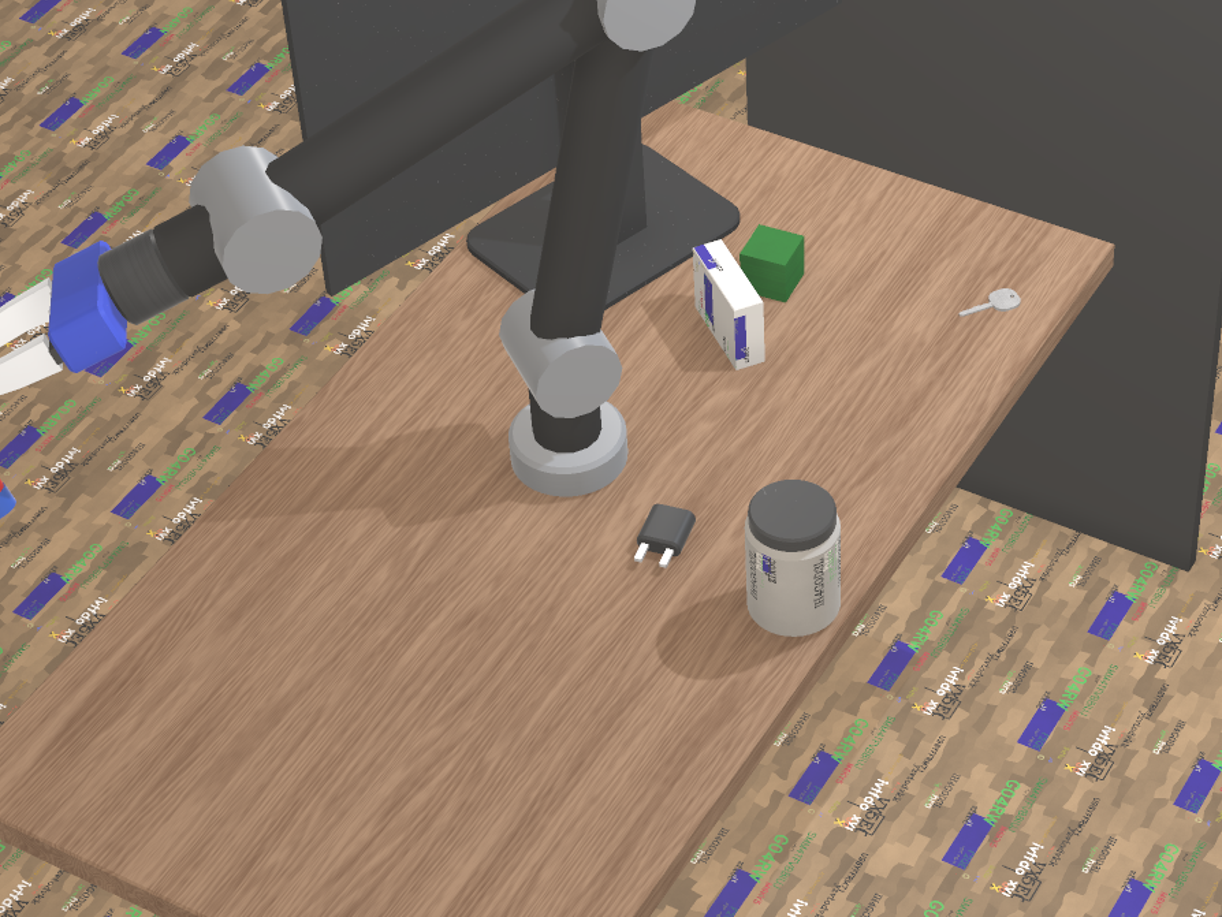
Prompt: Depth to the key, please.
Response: 2.78 meters

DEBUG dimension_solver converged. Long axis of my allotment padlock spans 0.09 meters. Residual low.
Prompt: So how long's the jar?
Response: 0.13 meters

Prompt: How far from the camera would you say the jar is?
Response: 2.43 meters

